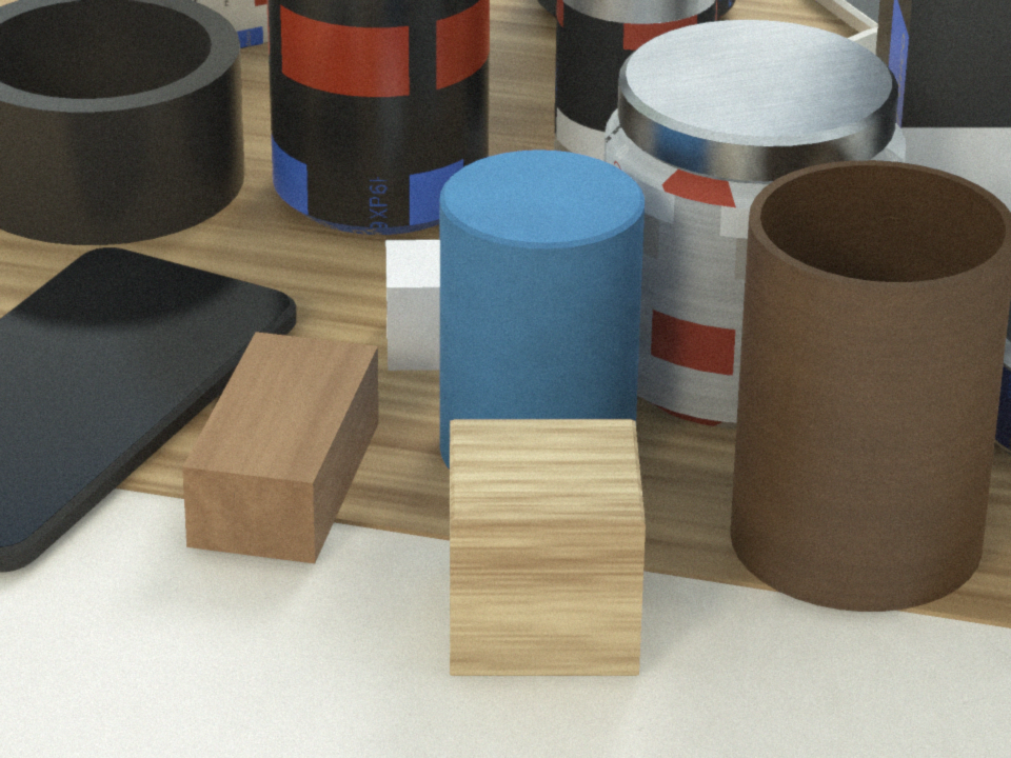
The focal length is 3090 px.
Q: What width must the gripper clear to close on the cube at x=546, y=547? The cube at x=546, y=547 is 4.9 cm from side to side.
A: 4.9 cm.
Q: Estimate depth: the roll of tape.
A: 97.8 cm.
